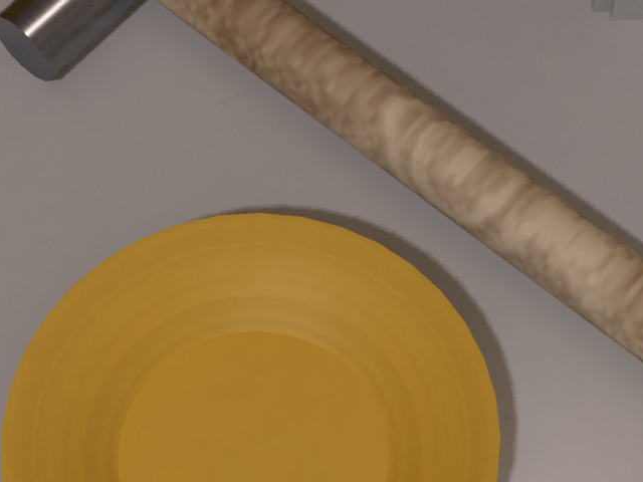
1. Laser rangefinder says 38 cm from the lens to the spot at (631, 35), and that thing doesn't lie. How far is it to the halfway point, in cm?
That would be 19 cm.
